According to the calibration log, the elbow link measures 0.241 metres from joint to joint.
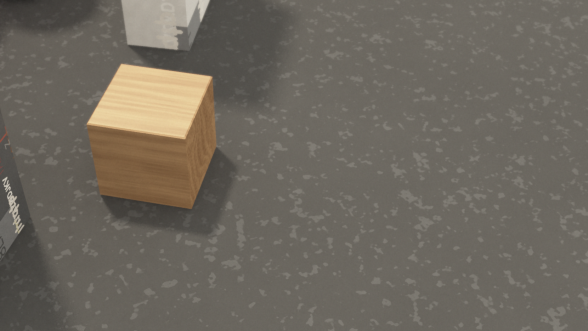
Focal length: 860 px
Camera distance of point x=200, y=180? 0.417 metres
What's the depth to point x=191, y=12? 0.491 metres
